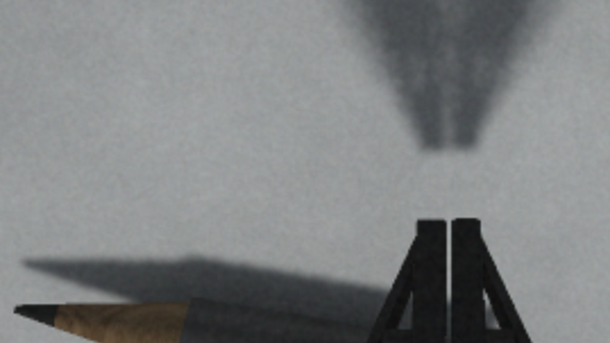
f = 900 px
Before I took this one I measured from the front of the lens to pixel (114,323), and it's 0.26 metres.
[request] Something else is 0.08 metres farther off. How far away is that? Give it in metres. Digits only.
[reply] 0.34
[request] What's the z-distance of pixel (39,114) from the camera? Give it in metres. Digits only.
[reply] 0.244
